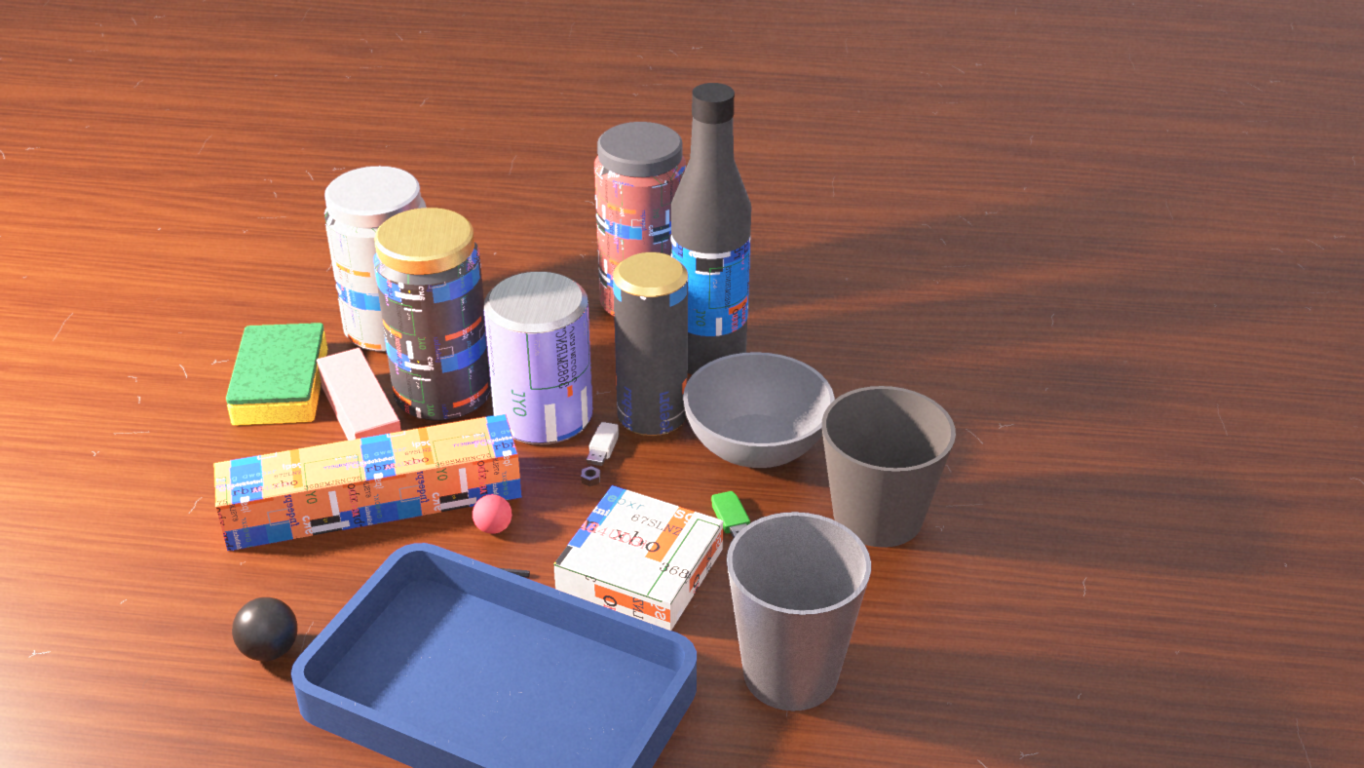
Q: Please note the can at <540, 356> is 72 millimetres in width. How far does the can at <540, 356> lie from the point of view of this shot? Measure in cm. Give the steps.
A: Real size = 7.2 cm (from the question)
Endpoints: (489, 360), (590, 355)
Size in the image = sqrt((590 - 489)^2 + (360 - 355)^2) = 101 px
Focal length ≈ 1490 px
Distance = focal length * real size / size in the image = 1490 * 7.2 / 101 = 106.2 cm
